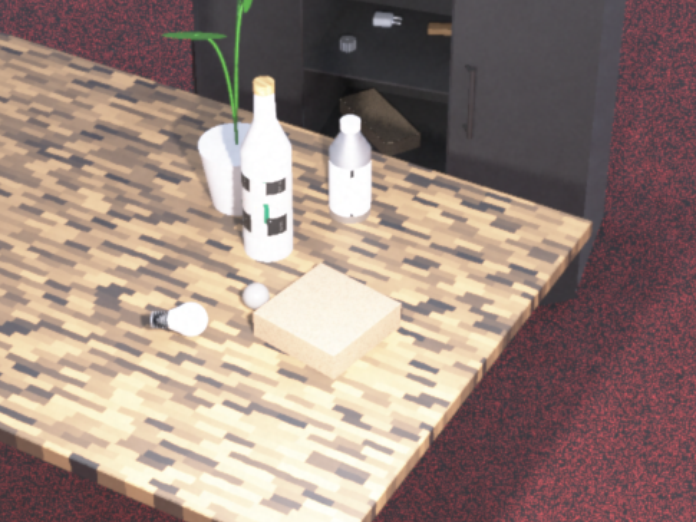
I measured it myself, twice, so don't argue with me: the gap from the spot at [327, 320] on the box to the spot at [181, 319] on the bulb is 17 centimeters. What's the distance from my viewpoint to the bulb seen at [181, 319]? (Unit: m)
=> around 2.15 meters
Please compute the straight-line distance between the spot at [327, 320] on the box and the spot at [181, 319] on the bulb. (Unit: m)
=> 0.17 meters
